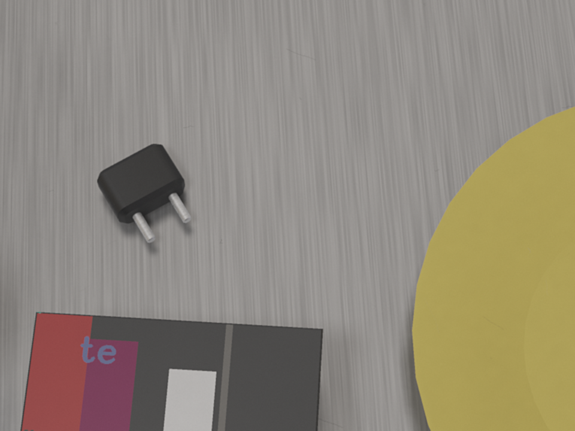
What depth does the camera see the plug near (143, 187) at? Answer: 65 cm
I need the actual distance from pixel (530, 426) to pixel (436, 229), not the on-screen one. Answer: 10 cm
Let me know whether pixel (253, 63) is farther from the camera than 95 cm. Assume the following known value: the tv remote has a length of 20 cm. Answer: no
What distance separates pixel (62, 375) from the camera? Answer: 56 cm
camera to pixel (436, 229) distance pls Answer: 64 cm
